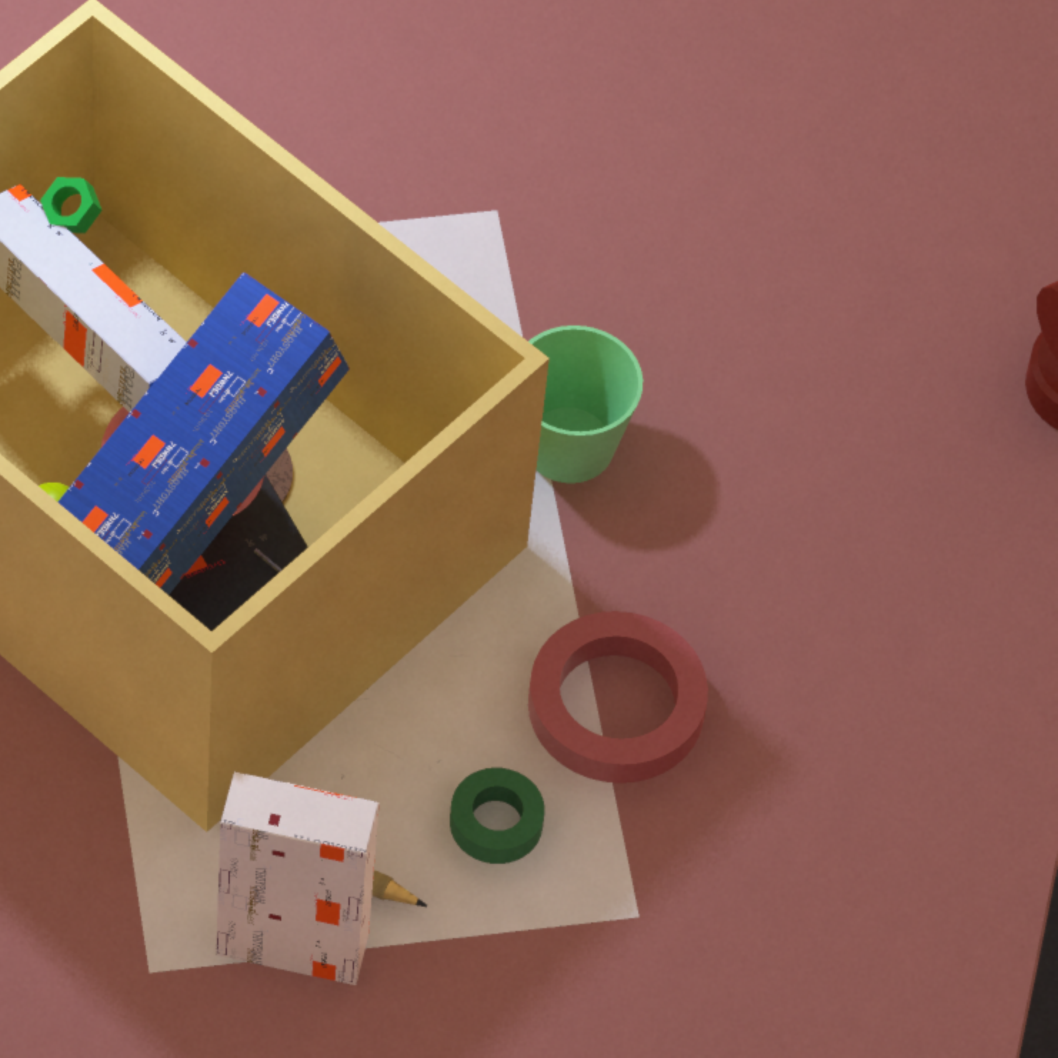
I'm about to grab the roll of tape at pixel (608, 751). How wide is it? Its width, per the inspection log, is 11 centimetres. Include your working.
Real size ~ 11.0 cm (given)
No estimate is needed, so the answer is 11.0 cm.
